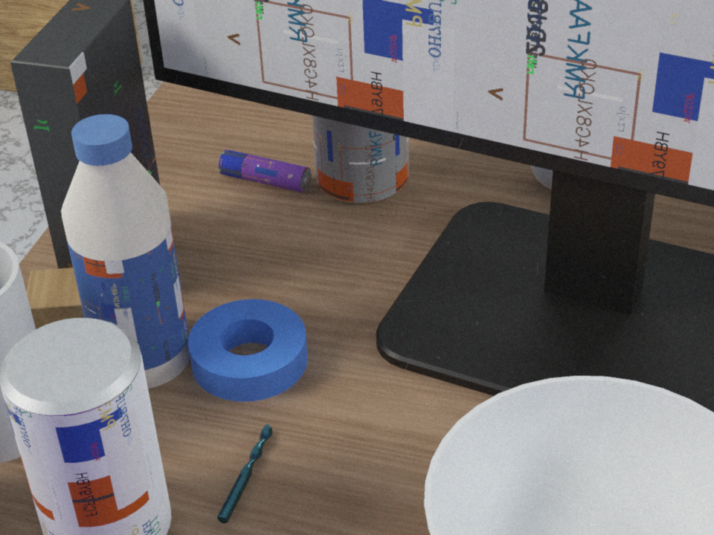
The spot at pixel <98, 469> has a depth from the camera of 604 mm.
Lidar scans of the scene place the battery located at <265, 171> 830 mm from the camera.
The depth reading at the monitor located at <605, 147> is 647 mm.
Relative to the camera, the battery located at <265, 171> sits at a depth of 830 mm.
